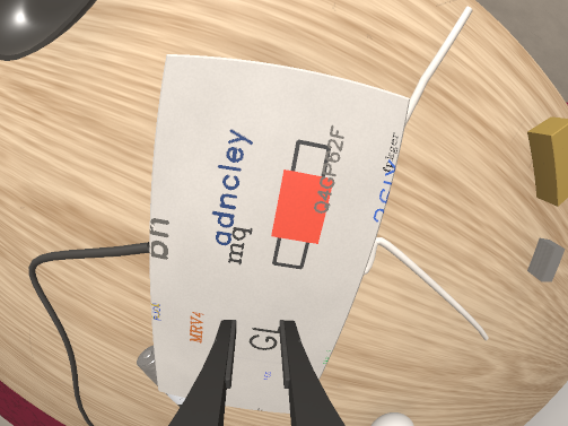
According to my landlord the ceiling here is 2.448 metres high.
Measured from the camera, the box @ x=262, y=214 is 0.086 metres away.
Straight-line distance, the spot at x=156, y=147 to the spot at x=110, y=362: 0.19 metres.
